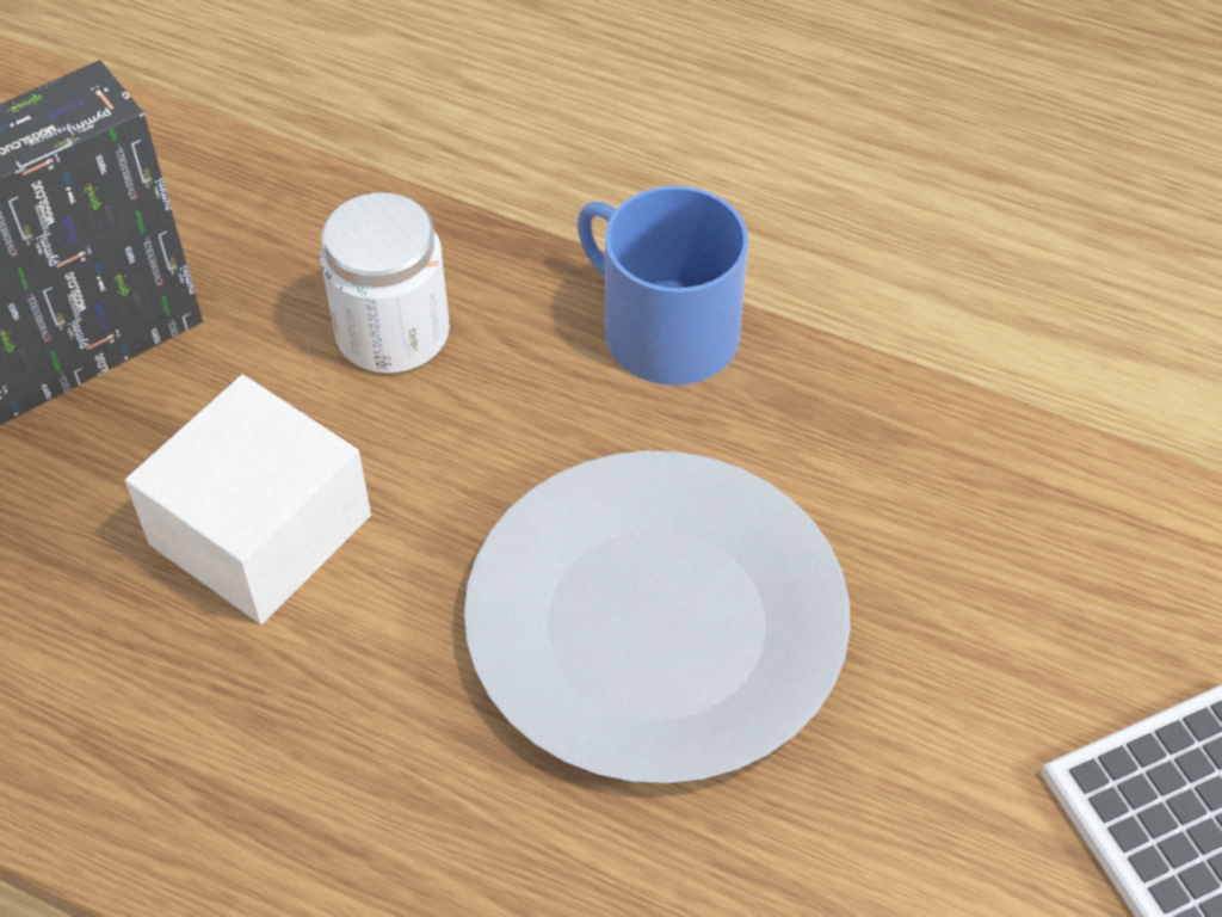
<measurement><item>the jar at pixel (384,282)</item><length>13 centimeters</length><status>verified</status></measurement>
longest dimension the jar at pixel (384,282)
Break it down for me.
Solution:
Real size ≈ 13.0 cm (as stated)
No estimate is needed, so the answer is 13.0 cm.
